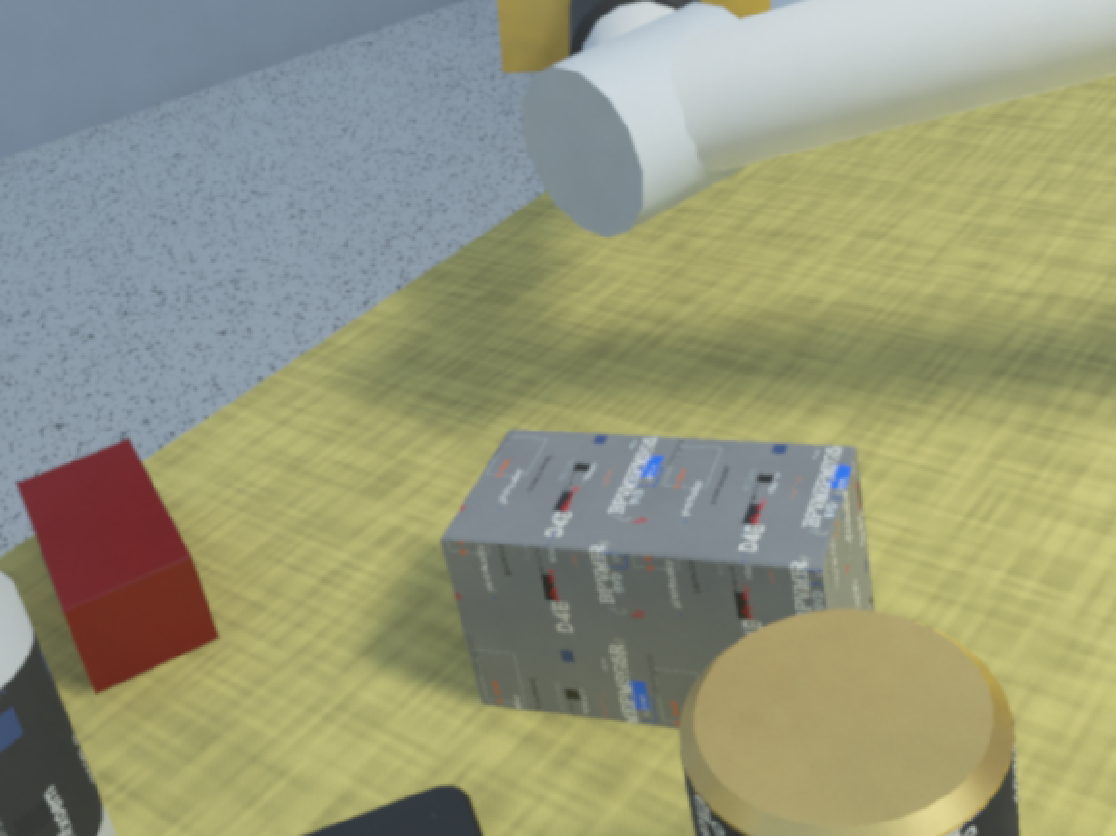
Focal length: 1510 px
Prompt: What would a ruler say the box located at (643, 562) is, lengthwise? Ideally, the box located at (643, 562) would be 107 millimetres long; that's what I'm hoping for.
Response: 138 millimetres

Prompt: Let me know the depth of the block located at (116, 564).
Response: 555 millimetres

